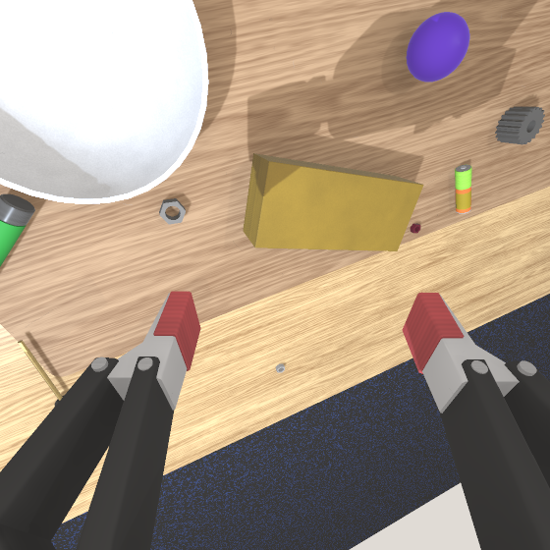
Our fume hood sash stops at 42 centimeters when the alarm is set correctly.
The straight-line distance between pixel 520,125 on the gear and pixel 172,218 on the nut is 32.5 centimeters.
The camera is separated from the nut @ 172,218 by 21.8 centimeters.
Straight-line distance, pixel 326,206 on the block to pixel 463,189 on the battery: 17.4 centimeters.
